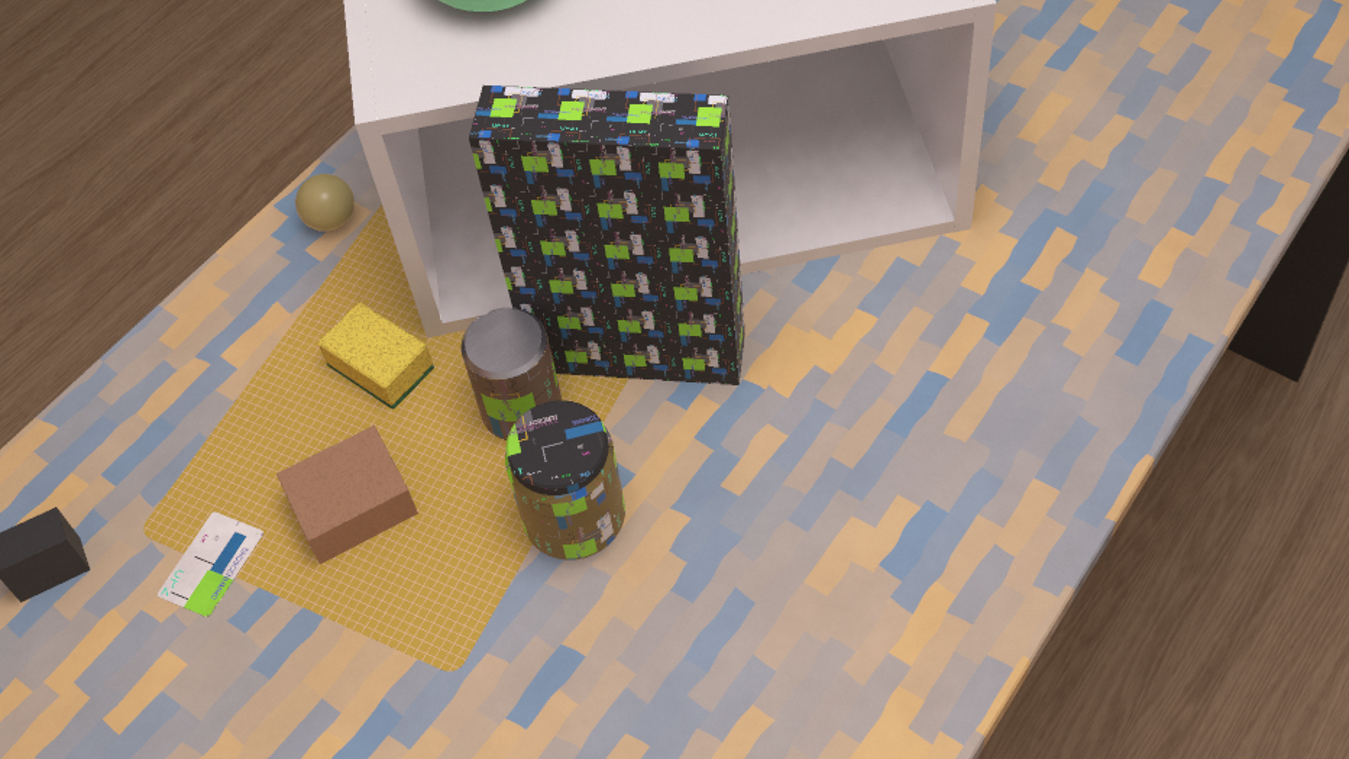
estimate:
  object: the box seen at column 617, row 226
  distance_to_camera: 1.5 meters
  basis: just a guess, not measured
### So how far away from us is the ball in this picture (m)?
Estimated at 1.57 meters.

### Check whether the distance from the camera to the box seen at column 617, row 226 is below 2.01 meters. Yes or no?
Yes

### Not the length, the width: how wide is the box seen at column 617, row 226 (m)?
Probably around 0.2 meters.

